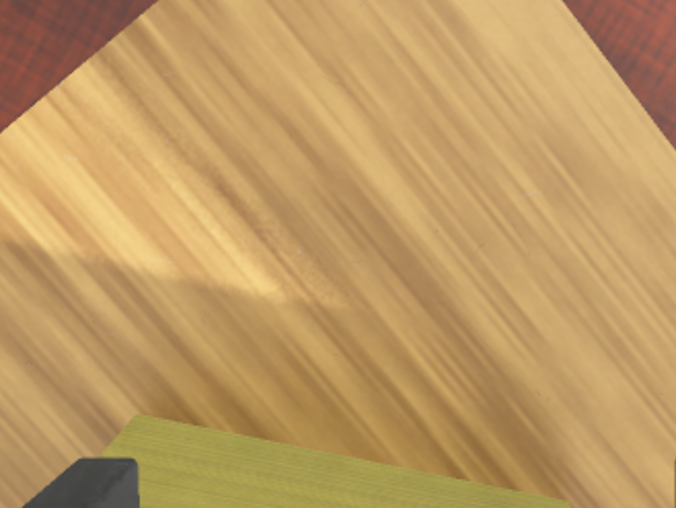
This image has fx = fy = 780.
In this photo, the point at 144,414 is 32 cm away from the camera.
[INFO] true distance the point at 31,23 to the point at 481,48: 17.1 cm
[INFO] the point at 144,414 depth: 32 cm
